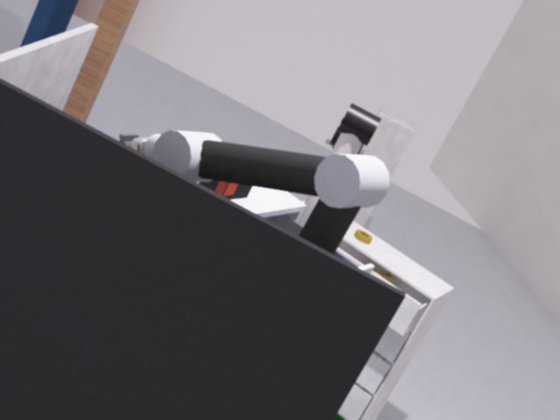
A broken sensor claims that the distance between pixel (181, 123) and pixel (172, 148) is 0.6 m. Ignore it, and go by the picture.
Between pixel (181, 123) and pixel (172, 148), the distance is 4.1 m.
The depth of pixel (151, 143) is 2.2 m.
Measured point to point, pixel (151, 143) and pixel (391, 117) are 2.8 m apart.
